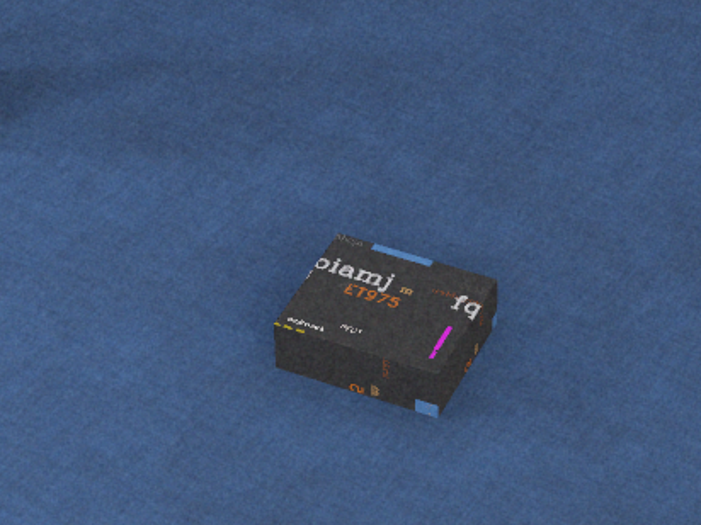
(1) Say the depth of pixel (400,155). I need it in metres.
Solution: 1.42 metres
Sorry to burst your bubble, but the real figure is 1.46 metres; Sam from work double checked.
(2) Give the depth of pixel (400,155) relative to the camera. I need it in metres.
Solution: 1.46 metres
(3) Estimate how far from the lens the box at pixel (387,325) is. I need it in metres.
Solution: 1.31 metres
